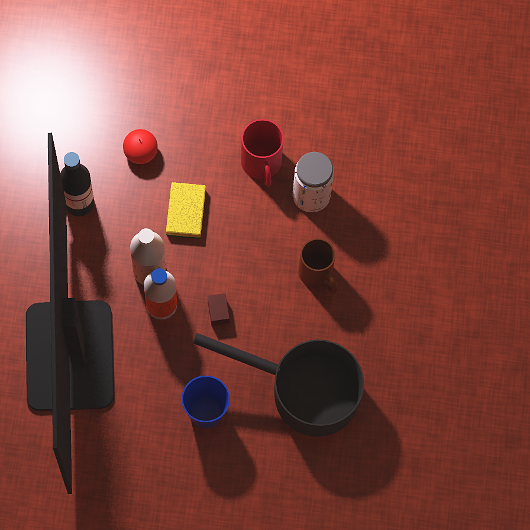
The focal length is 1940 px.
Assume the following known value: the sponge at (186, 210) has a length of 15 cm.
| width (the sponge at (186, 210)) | 9 cm |
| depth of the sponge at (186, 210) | 522 cm |
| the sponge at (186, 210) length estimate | 15 cm |
